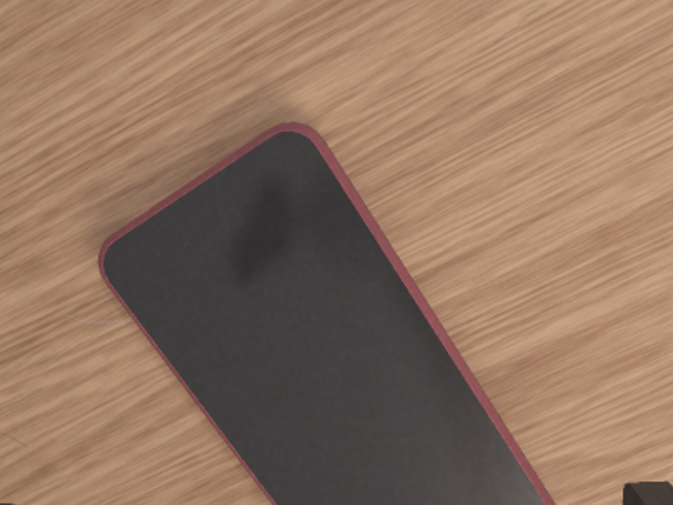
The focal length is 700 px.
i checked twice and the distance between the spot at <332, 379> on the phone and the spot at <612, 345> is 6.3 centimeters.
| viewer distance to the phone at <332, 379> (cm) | 15.3 |
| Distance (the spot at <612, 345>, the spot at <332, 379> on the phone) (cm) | 6.3 |
